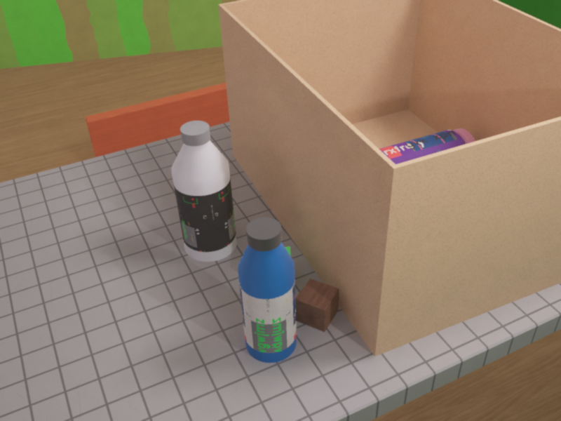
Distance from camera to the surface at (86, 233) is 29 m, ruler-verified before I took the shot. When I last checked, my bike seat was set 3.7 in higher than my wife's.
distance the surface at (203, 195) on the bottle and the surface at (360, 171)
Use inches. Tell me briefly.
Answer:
About 8 in, straight-line.
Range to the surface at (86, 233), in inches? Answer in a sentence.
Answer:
It looks closer to 29.4 in, so I'd double-check that 29 m.
